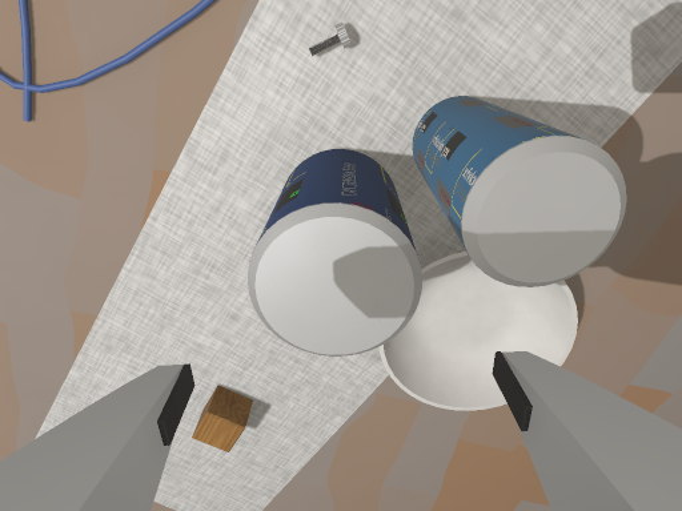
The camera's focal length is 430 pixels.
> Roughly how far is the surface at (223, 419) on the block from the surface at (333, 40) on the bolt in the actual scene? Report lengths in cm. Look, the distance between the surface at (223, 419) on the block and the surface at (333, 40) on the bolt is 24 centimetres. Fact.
24 centimetres
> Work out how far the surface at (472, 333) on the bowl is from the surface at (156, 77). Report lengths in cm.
approximately 23.9 centimetres
